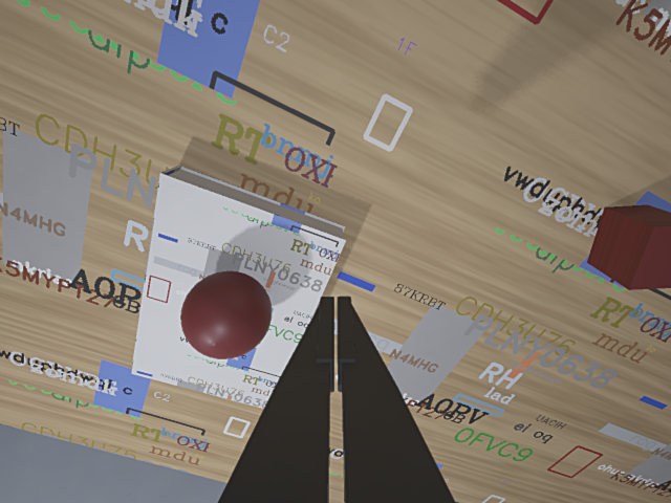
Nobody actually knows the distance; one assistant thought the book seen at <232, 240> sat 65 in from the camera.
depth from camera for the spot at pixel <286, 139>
8.4 in.
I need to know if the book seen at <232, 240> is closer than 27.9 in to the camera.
Yes.
